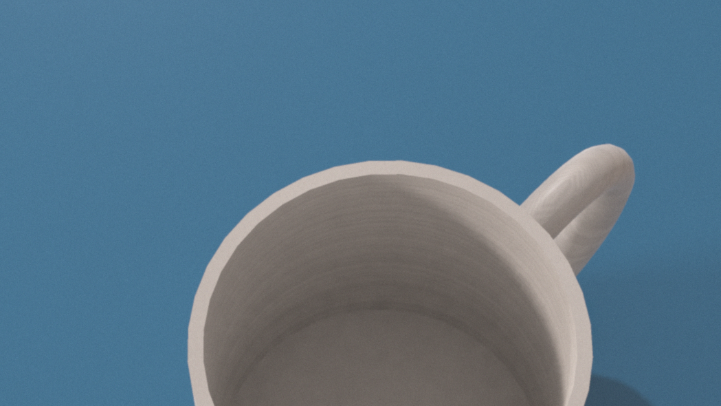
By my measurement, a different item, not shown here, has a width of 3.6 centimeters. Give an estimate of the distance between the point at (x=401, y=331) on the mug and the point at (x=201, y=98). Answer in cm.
They're about 7.9 centimeters apart.
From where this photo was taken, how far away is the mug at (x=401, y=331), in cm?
50 centimeters.
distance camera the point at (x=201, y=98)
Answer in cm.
Roughly 52.9 centimeters from the viewpoint.
